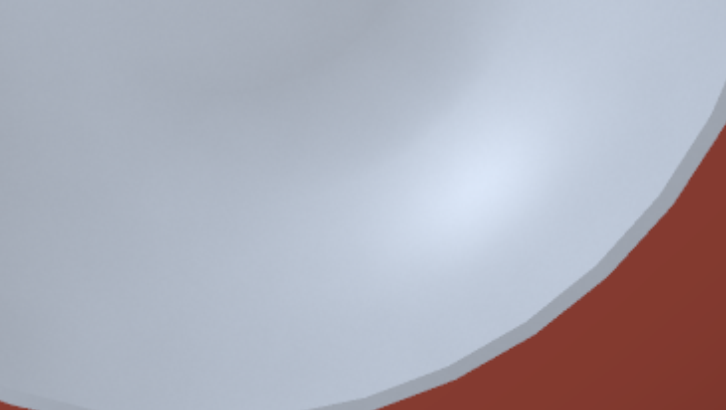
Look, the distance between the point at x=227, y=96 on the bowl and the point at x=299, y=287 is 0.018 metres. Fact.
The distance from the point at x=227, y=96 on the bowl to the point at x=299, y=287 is 0.018 metres.
